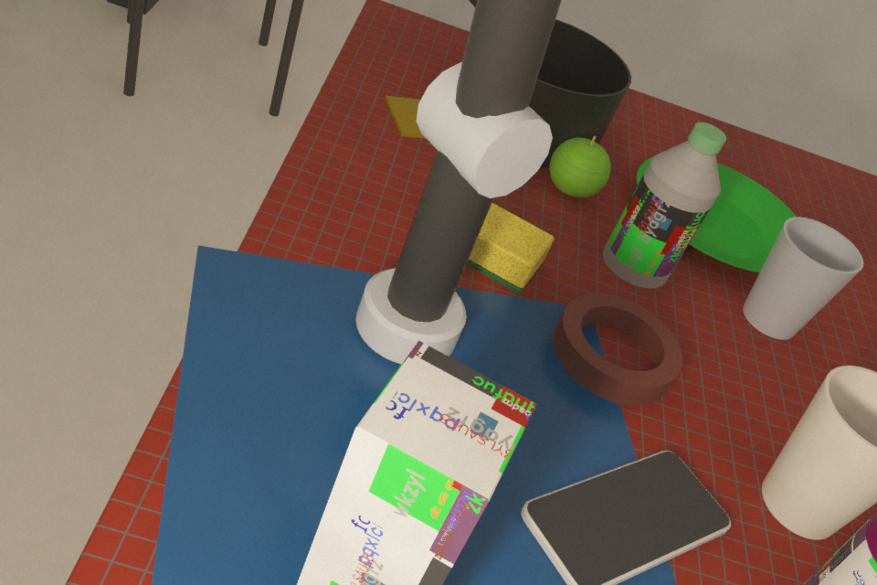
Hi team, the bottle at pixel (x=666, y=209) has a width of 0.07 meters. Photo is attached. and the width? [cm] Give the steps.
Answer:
Actual size: about 7.0 cm (as stated)
No estimate is needed, so the answer is 7.0 cm.
